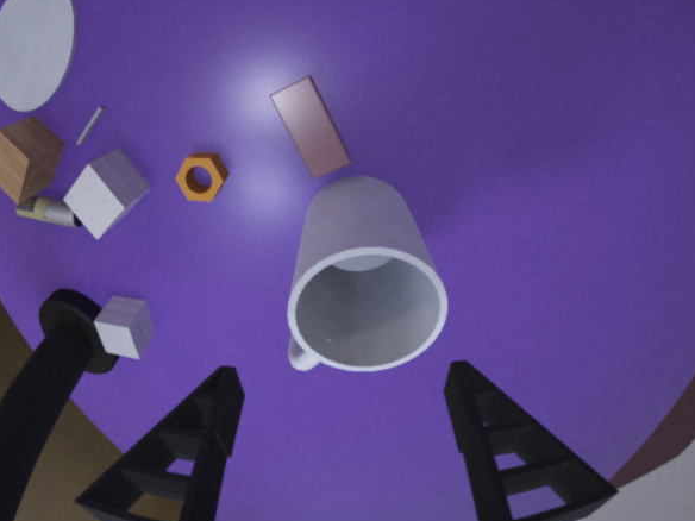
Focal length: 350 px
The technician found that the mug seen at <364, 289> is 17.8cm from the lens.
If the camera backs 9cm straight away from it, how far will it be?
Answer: 26.8cm
